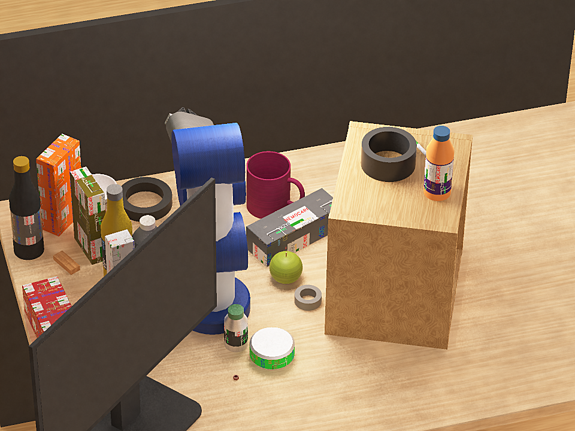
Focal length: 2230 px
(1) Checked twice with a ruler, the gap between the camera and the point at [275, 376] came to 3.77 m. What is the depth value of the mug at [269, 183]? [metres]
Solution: Around 4 m.
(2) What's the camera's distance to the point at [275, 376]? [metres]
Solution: 3.77 m.
